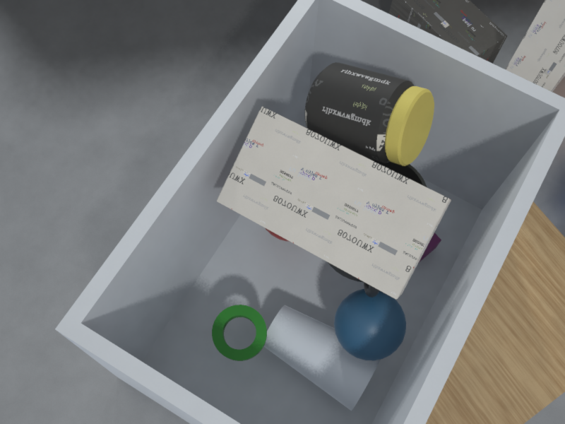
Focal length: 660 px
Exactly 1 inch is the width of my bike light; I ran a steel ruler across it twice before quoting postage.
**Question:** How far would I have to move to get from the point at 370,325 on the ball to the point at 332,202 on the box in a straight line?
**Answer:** ~5 inches

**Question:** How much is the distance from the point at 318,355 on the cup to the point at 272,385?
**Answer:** ~3 inches

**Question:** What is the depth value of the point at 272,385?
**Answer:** ~26.8 inches

